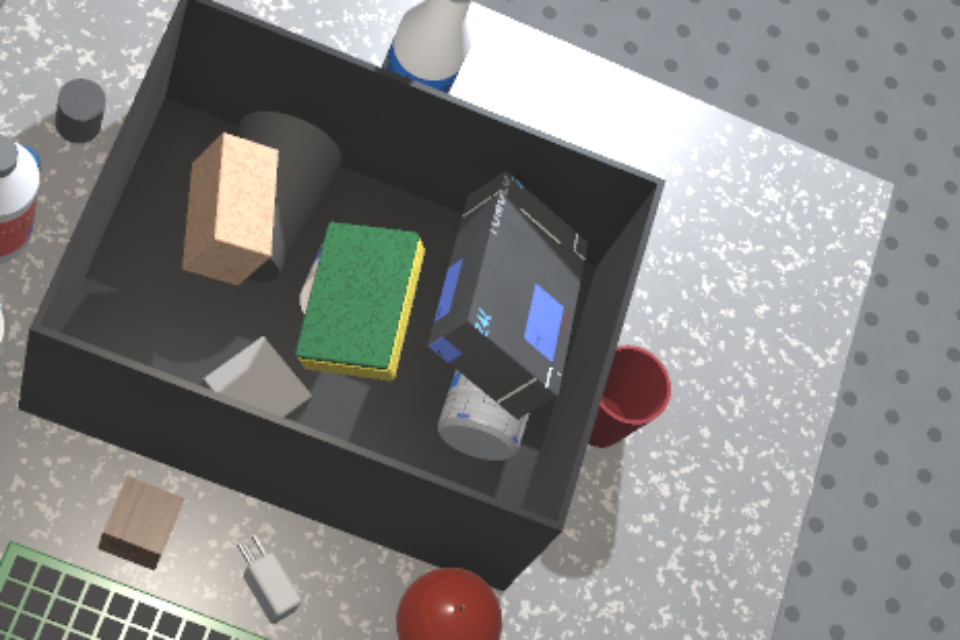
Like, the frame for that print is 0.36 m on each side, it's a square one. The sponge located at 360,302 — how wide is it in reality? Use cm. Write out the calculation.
Distance ≈ 156.4 cm
Edges: (312, 289), (410, 312)
Apparent size = √((410 - 312)² + (312 - 289)²) = 101 px
Focal length ≈ 2110 px
Real size = distance · apparent size / focal length = 156.4 · 101 / 2110 = 7.5 cm
